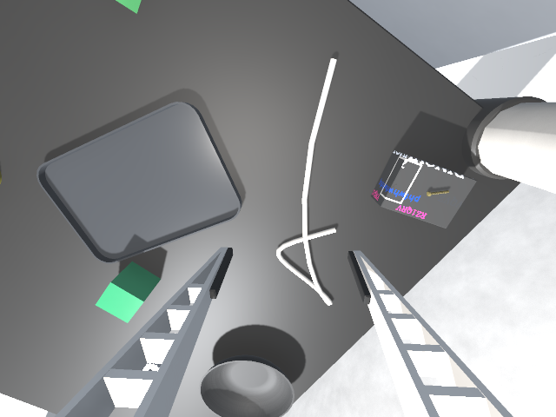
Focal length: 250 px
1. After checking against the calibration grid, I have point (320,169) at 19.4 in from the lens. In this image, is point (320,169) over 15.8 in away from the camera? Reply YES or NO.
YES
